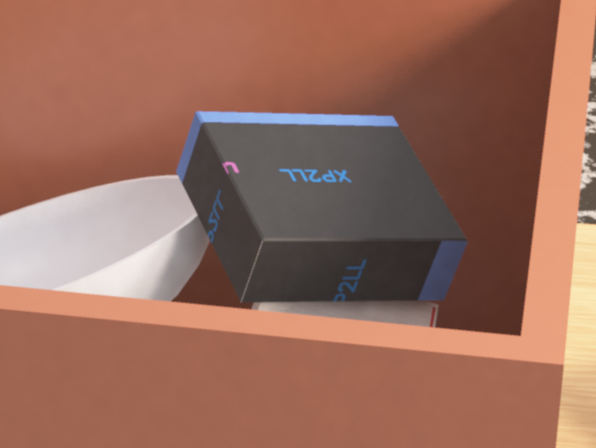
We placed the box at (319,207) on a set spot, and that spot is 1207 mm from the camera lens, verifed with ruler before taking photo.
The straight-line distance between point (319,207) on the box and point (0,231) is 230 mm.
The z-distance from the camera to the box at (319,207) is 1207 mm.
